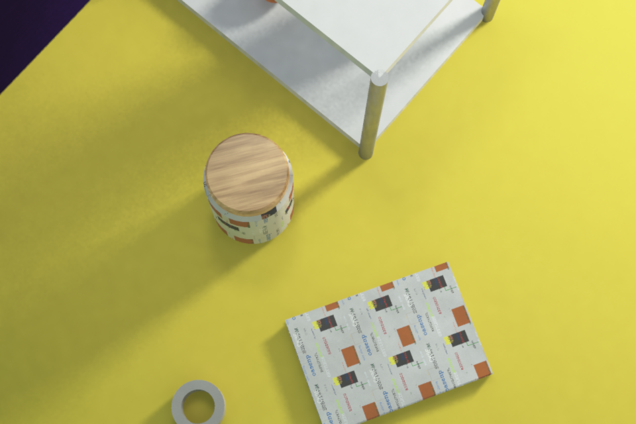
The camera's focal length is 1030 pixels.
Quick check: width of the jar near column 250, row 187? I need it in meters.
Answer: 0.081 meters
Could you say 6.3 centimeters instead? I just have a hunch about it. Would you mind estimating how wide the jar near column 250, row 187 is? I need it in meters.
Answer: 0.081 meters
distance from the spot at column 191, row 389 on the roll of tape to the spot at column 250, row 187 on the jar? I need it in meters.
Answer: 0.206 meters
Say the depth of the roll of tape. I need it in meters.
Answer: 0.979 meters
